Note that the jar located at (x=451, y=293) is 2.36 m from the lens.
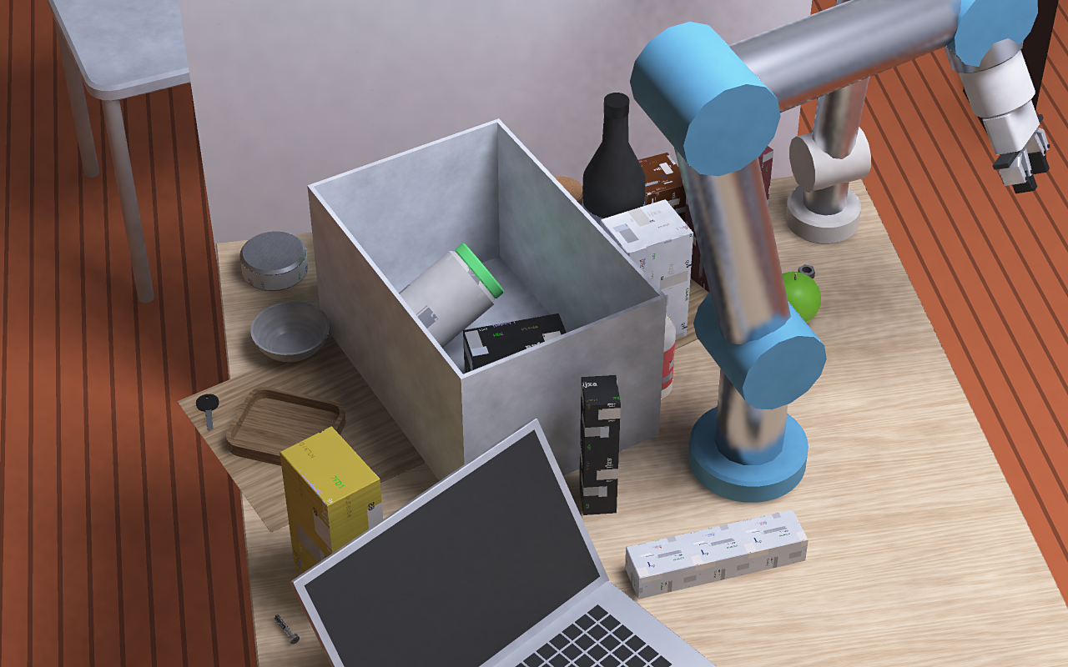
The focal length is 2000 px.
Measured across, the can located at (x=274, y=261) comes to 0.08 m.
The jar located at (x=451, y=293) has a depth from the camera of 2.36 m.
